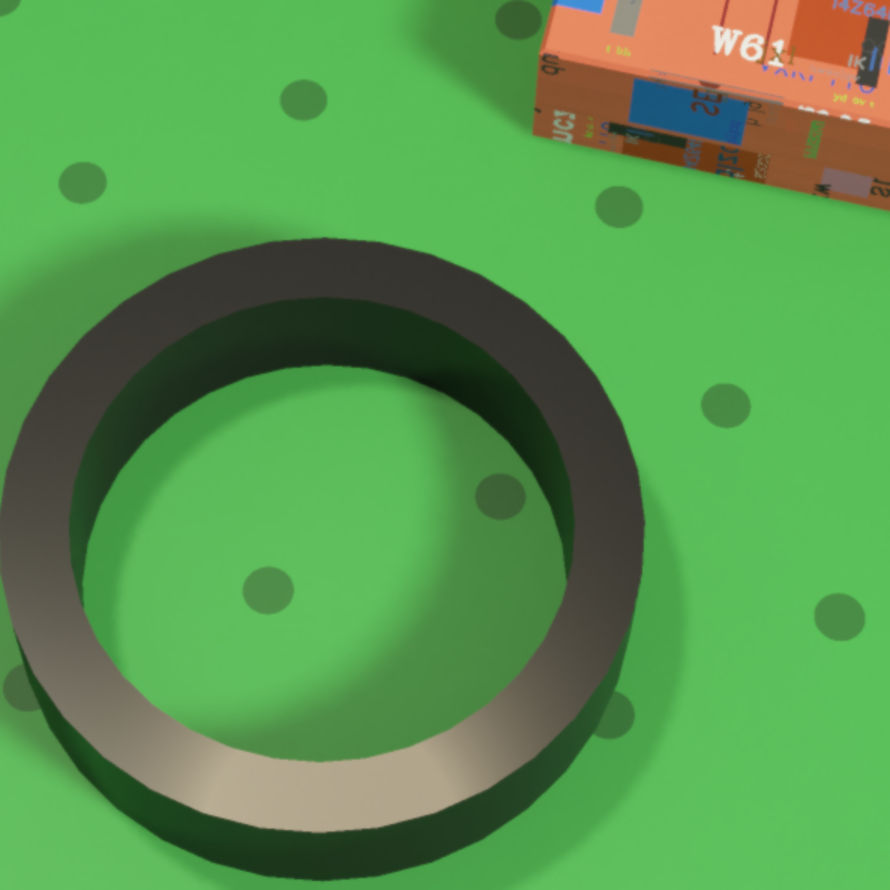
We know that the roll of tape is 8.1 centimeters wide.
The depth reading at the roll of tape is 41.3 centimeters.
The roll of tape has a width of 8.1 centimeters.
